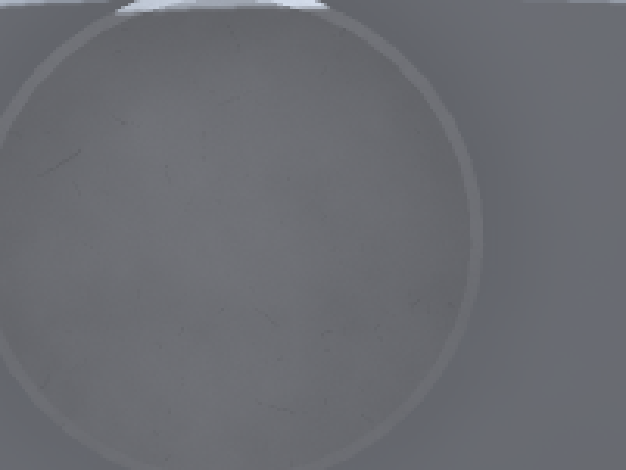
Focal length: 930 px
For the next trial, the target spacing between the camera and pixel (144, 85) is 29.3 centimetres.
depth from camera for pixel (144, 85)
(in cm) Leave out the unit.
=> 23.6
